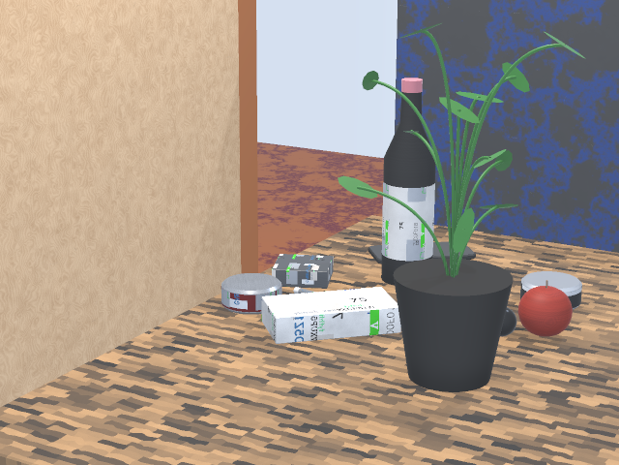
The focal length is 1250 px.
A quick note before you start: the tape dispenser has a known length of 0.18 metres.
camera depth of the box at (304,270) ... 1.8 metres
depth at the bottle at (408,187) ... 1.8 metres
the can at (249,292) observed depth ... 1.7 metres
